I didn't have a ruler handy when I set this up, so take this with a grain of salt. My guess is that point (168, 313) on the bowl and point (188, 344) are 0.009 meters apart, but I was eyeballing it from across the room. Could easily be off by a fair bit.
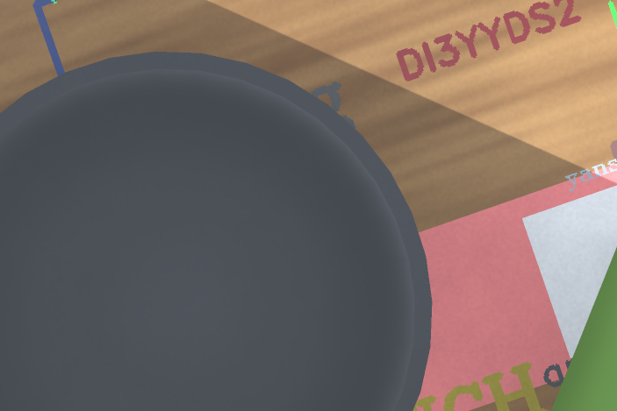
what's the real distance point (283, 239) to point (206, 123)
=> Approximately 0.027 meters
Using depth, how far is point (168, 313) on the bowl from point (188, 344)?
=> Approximately 0.007 meters
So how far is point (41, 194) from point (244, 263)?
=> Approximately 0.04 meters
